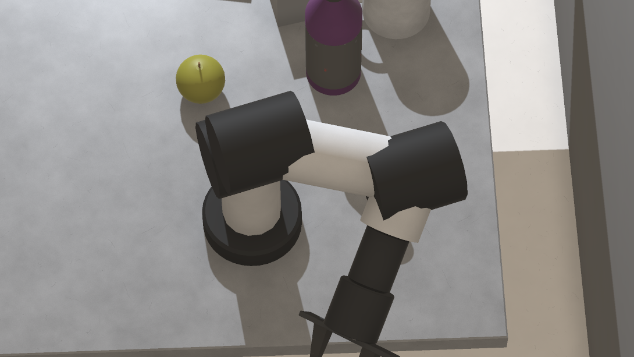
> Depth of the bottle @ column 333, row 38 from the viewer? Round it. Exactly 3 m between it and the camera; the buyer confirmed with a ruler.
3 m
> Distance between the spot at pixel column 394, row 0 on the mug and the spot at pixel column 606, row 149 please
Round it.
0.5 m
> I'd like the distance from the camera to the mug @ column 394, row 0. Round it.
3.1 m
